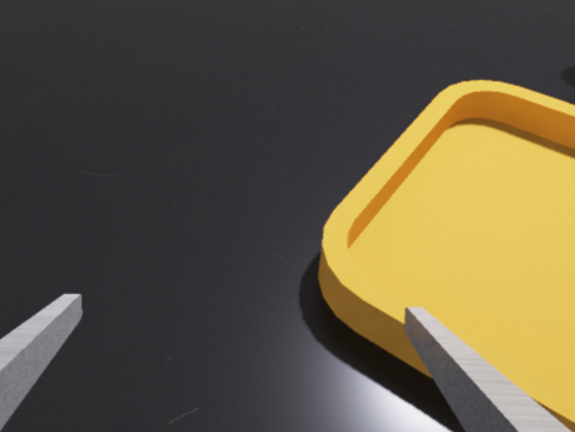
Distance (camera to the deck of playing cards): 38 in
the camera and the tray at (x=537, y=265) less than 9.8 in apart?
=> Yes.
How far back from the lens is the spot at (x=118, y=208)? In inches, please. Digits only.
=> 8.6
